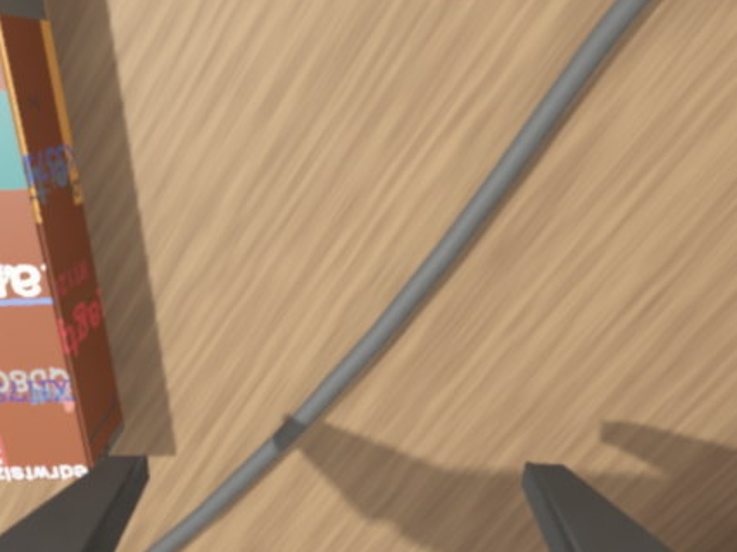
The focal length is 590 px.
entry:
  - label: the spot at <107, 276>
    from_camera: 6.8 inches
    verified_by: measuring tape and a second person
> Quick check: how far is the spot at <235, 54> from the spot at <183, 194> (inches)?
1.6
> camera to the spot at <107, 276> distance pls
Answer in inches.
6.8
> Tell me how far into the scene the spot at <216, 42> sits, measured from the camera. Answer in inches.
6
